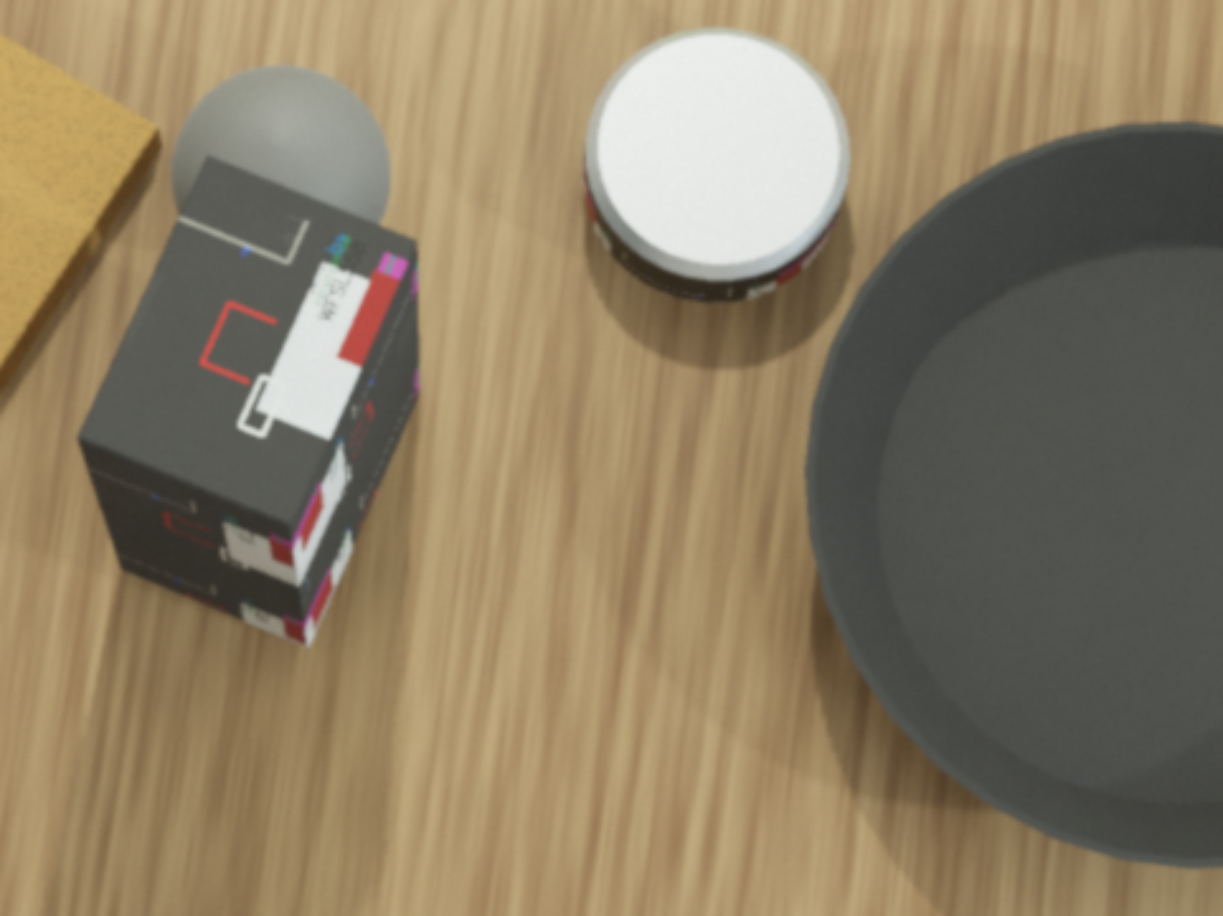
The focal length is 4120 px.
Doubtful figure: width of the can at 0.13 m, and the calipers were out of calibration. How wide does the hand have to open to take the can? 0.08 m.
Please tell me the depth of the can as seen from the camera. 1.32 m.
